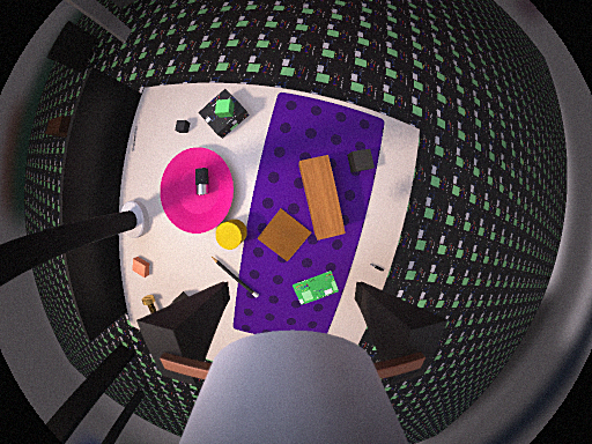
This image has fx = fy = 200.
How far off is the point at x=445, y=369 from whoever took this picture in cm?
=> It's about 132.5 cm away.
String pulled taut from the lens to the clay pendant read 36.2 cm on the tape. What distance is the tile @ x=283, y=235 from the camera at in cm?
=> I'd estimate 38.1 cm.
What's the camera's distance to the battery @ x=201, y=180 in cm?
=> Roughly 34 cm from the viewpoint.
